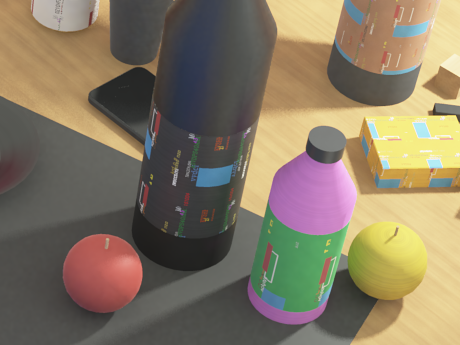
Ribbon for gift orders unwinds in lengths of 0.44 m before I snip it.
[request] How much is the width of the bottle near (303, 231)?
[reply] about 0.07 m
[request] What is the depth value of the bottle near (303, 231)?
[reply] about 1.33 m
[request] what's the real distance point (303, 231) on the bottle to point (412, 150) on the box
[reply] about 0.25 m
